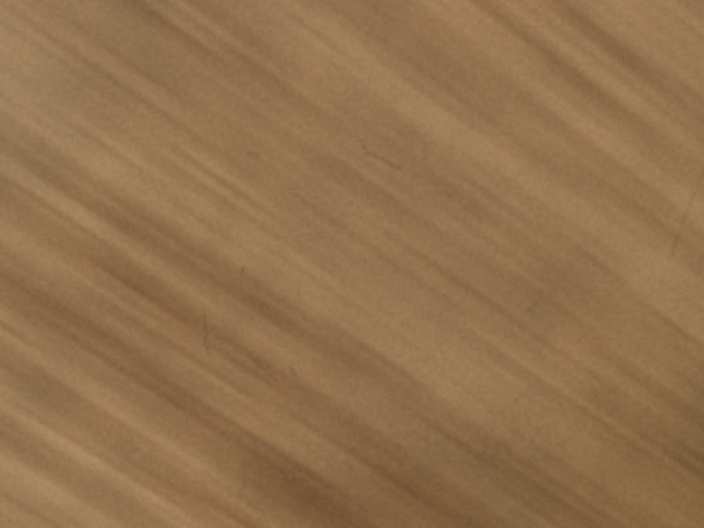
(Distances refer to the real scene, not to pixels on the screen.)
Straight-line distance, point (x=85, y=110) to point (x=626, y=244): 13.2 cm.
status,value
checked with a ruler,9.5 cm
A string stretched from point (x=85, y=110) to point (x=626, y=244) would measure 9.5 cm.
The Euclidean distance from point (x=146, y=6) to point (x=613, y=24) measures 7.6 cm.
